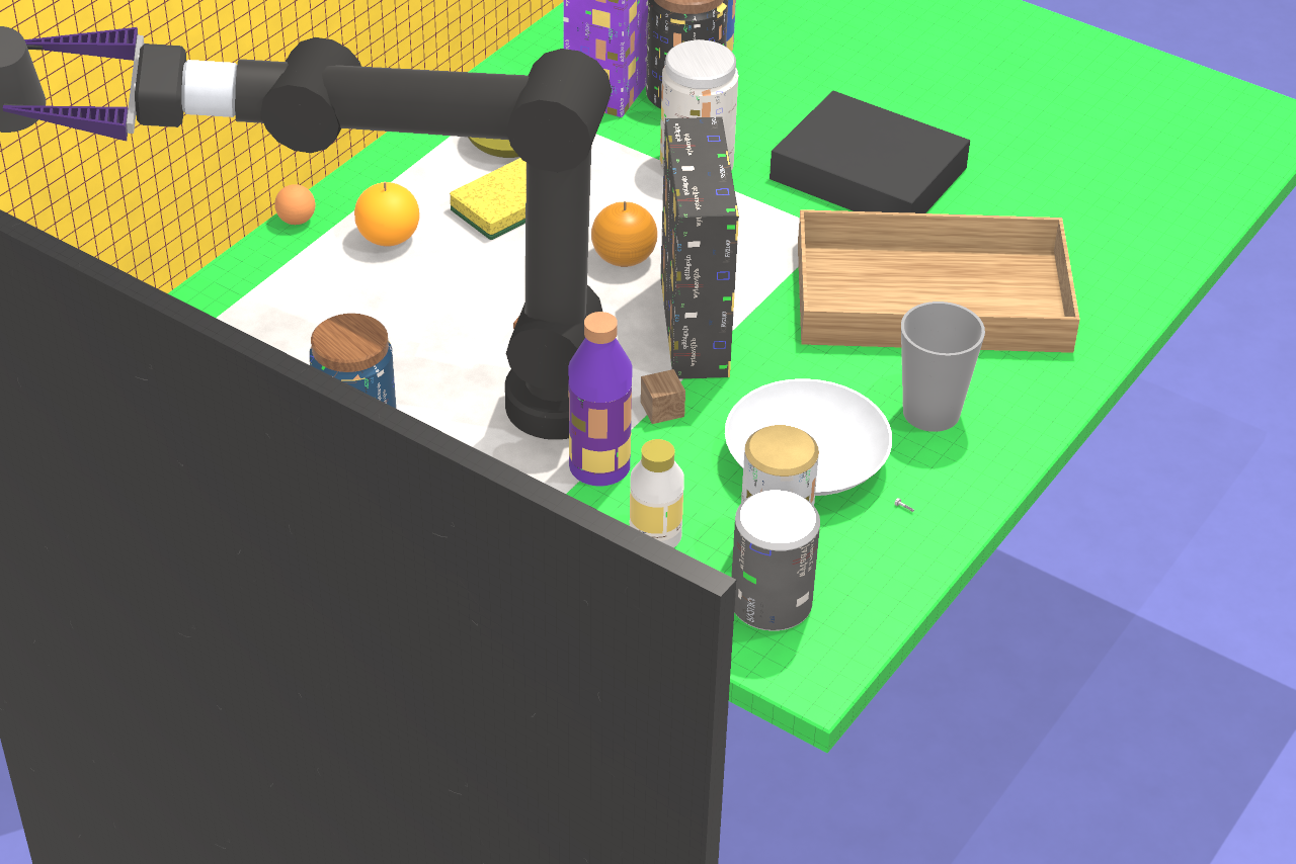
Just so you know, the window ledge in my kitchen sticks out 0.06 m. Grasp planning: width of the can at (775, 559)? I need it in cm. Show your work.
Distance from the camera ≈ 204.3 cm
Opposite edges: (734, 557), (815, 563)
Apparent size = √((815 − 734)² + (563 − 557)²) = 81 px
Focal length ≈ 2350 px
Actual size = distance from the camera × apparent size / focal length = 204.3 × 81 / 2350 = 7.0 cm
